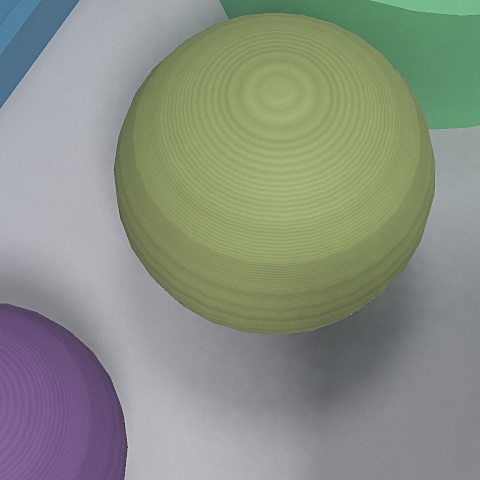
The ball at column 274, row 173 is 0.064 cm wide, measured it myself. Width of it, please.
Roughly 0.064 meters. The 0.064 cm figure must have the wrong number or unit.
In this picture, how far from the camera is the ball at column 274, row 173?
Roughly 0.241 meters.
